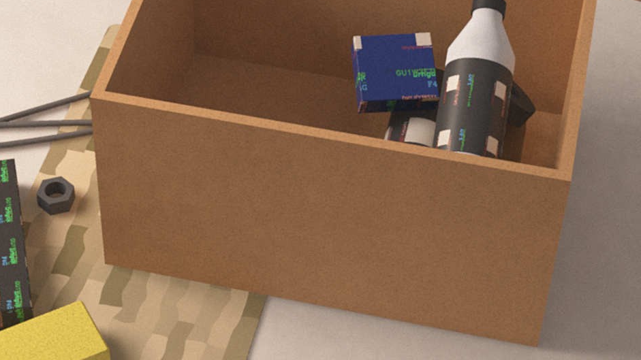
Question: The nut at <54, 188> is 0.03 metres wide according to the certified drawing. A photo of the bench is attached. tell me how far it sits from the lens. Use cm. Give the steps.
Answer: Actual size ≈ 3.0 cm (from the question)
Endpoints: (37, 199), (74, 191)
Size in pixels = √((74 − 37)² + (199 − 191)²) = 38 px
Focal length ≈ 1710 px
Depth = focal length × actual size / size in pixels = 1710 × 3.0 / 38 = 135.0 cm
